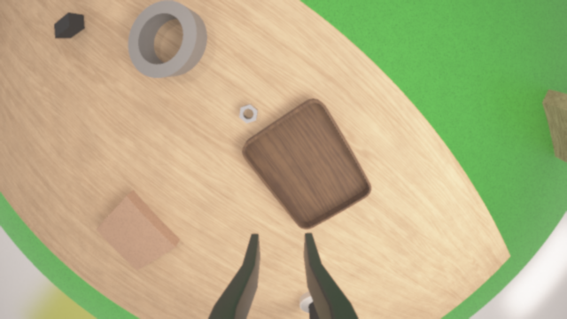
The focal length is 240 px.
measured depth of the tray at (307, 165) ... 15.2 inches.
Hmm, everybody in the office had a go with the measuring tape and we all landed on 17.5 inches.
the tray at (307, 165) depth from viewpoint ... 17.5 inches.
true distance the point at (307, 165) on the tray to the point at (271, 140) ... 3.3 inches.
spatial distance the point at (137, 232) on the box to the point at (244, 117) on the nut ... 15.3 inches.
